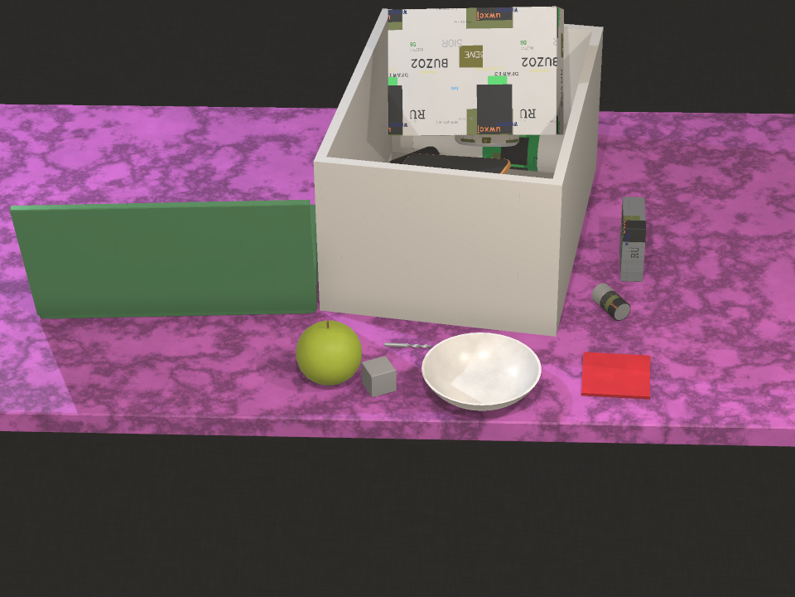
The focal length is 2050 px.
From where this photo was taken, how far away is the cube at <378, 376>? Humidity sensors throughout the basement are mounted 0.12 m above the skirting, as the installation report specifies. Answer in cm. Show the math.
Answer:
Actual size: about 4.3 cm
Endpoints: (361, 381), (395, 372)
Size in pixels = sqrt((395 - 361)^2 + (381 - 372)^2) = 35 px
Distance = focal length * actual size / size in pixels = 2050 * 4.3 / 35 = 251.9 cm
